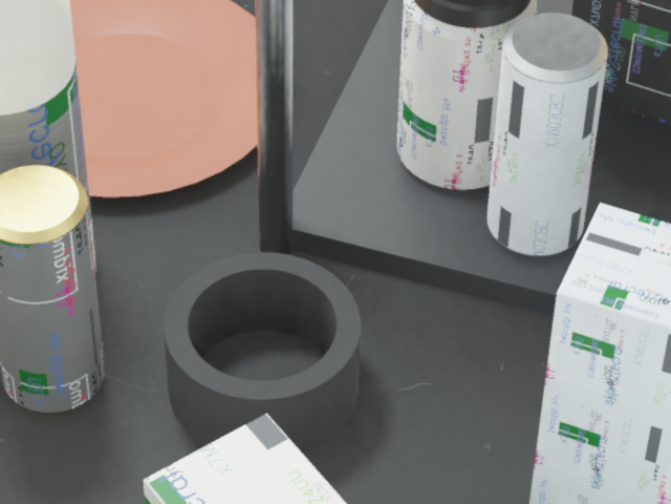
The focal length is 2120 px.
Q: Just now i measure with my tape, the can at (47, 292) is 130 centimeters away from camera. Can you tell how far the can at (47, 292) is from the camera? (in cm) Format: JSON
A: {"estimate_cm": 130}
